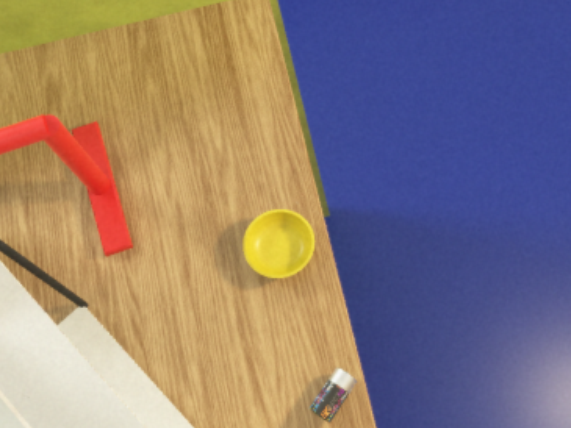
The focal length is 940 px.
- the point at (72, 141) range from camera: 38.1 inches.
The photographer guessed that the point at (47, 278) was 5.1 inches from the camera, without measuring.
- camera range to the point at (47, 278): 37.2 inches.
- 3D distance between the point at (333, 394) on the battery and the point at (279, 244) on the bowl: 7 inches.
